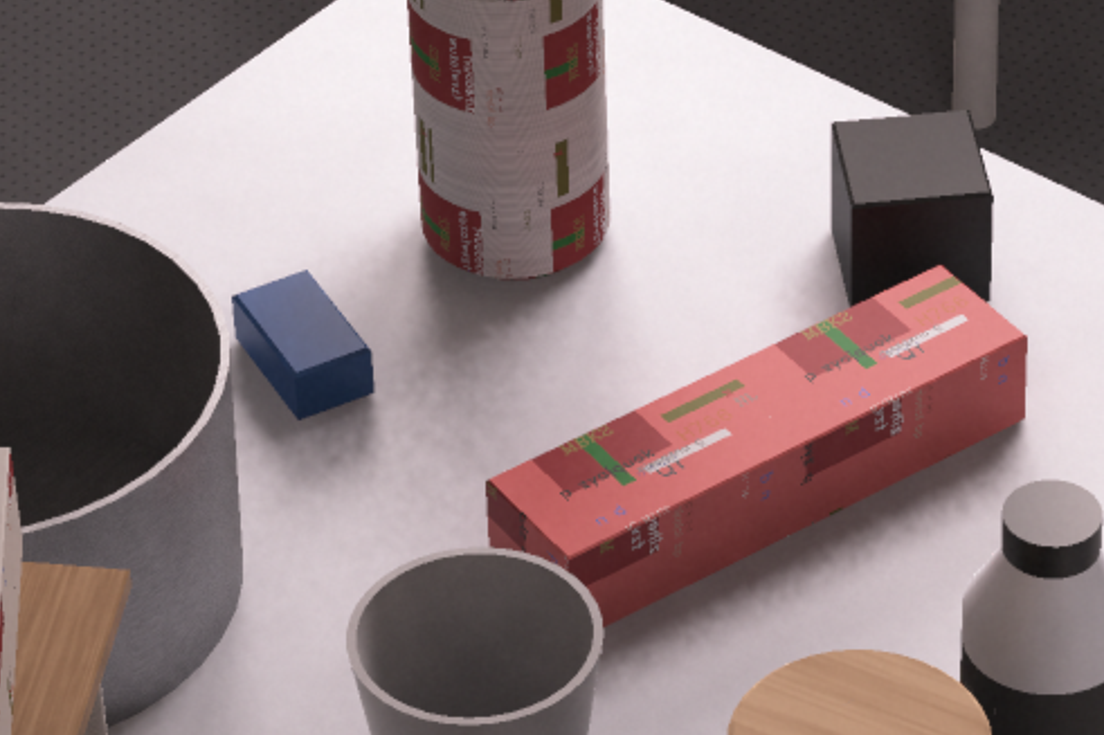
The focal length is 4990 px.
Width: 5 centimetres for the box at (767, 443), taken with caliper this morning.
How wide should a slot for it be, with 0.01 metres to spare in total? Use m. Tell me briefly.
It works out to 0.06 metres.

